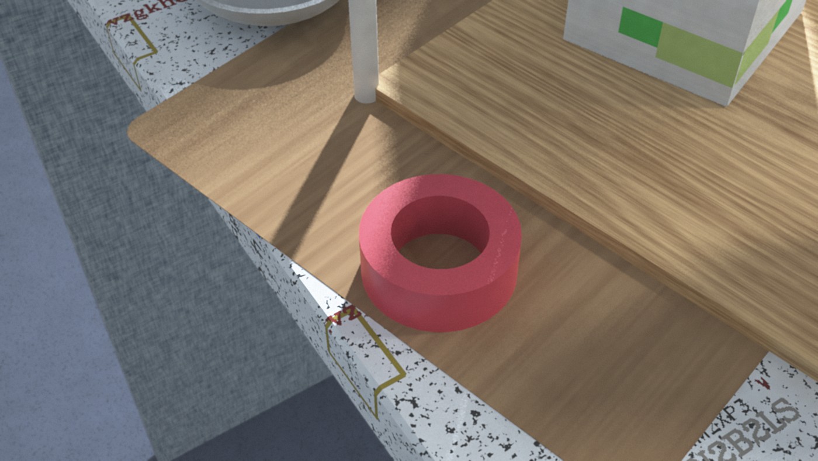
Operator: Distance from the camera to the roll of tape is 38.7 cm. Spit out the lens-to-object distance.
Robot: 38.7 cm
